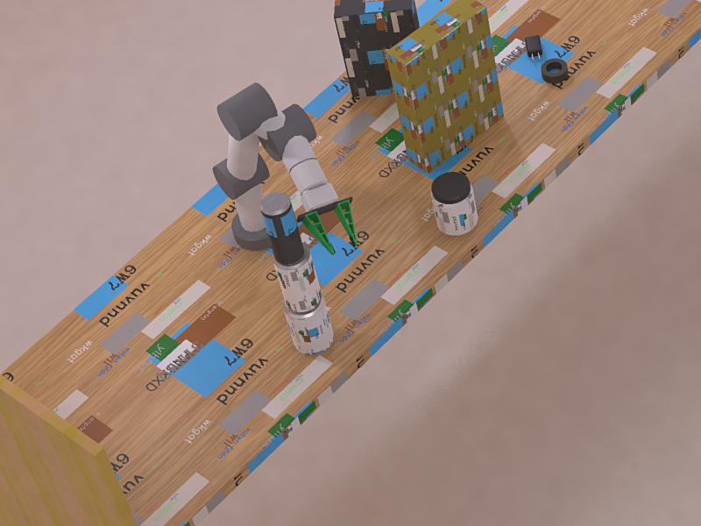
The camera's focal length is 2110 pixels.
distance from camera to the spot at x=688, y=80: 4.97 m
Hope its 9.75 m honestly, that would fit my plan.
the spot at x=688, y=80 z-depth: 4.97 m
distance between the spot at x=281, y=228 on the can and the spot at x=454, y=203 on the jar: 0.43 m
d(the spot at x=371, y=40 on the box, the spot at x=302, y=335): 0.67 m
